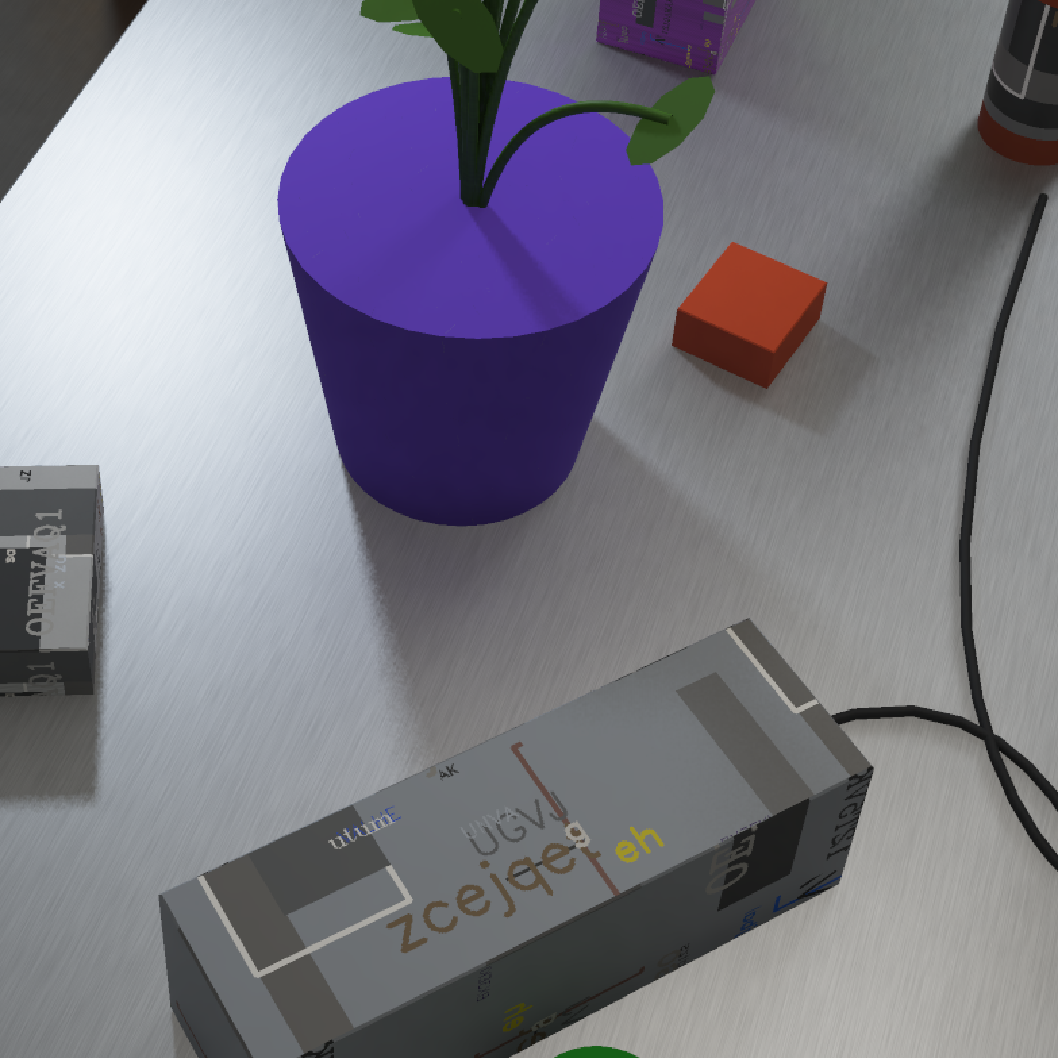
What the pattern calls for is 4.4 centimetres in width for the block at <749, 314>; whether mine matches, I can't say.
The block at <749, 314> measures 4.8 centimetres across.
